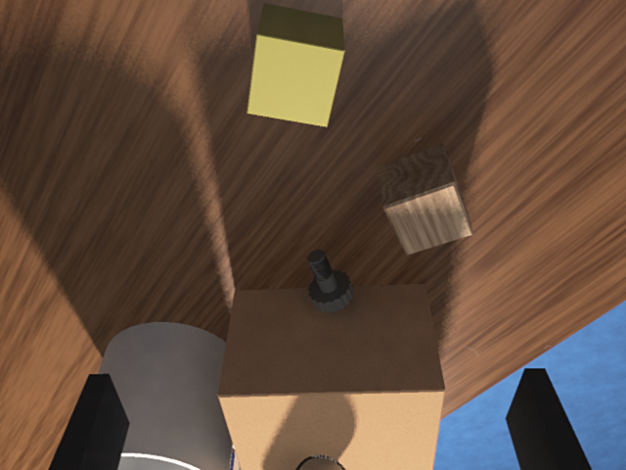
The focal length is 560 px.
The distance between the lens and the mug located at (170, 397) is 30.8 cm.
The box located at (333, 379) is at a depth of 27.4 cm.
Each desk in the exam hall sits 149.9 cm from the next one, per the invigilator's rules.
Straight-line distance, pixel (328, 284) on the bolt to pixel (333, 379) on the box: 5 cm.
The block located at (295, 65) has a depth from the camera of 20.2 cm.
